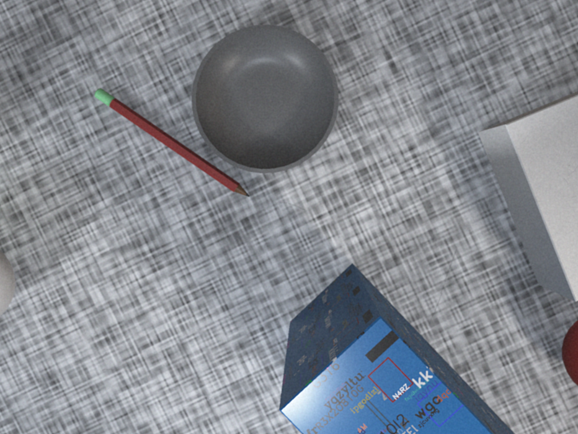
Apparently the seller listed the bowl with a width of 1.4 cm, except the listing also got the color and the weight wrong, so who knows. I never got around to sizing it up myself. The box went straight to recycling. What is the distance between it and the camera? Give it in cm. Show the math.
True size: about 10.3 cm
Endpoints: (191, 99), (338, 99)
Size in pixels = 338 - 191 = 147 px
Focal length: about 610 px
Depth = focal length * true size / size in pixels = 610 * 10.3 / 147 = 42.7 cm
